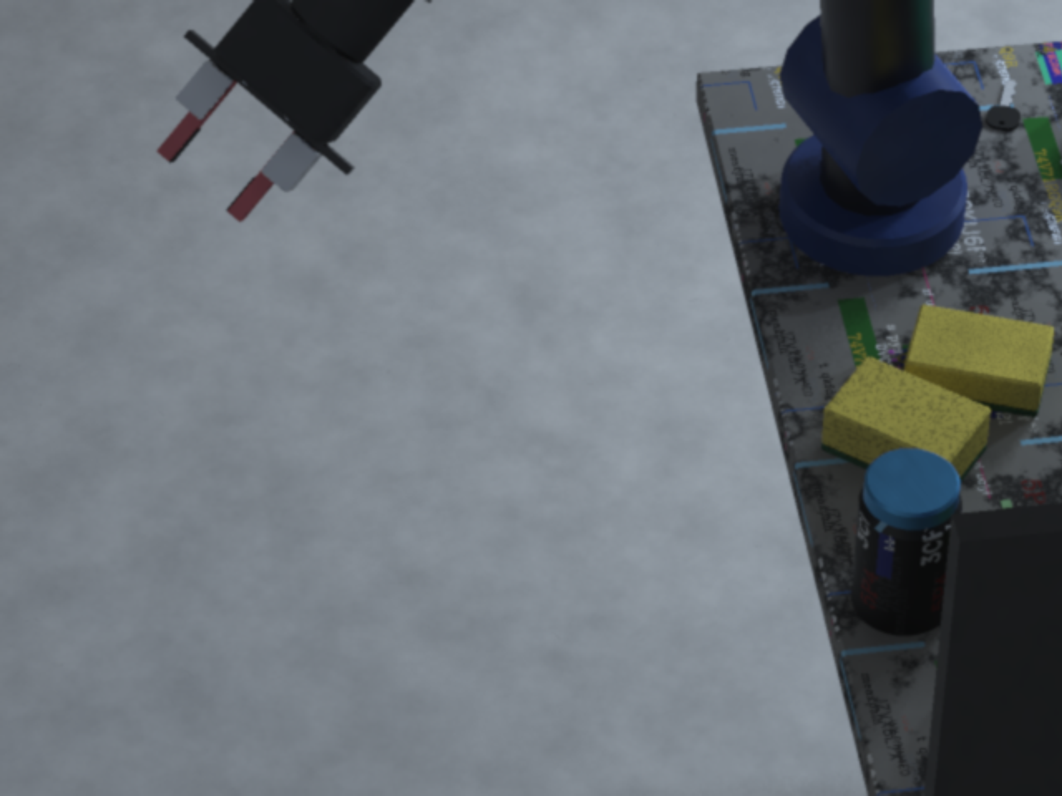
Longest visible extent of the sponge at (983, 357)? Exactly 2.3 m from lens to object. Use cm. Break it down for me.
Depth ≈ 230.0 cm (as stated)
Edge pixels: (909, 348), (1045, 372)
Size in the image = sqrt((1045 - 909)^2 + (372 - 348)^2) = 138 px
Focal length ≈ 4320 px
Real size = depth * size in the image / focal length = 230.0 * 138 / 4320 = 7.3 cm
